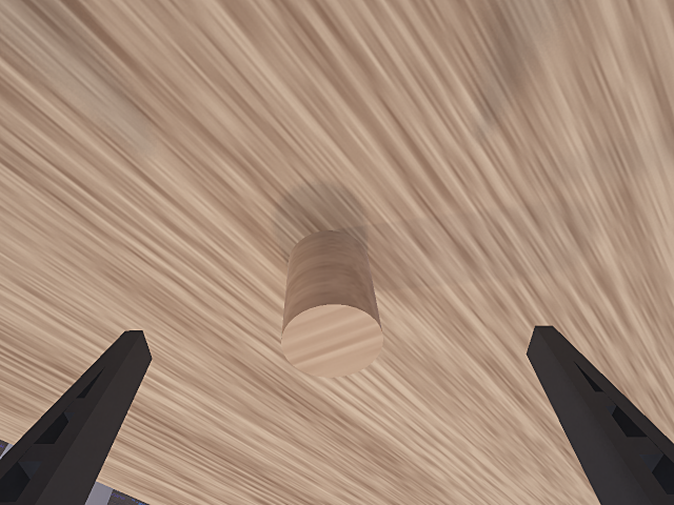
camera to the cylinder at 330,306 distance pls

13.1 cm

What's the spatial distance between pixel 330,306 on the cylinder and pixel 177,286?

8.3 cm

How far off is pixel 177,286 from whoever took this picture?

18.1 cm

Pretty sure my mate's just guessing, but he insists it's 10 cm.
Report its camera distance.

18.1 cm

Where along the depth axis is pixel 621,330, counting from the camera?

20.9 cm

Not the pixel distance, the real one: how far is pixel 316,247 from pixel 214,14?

8.3 cm

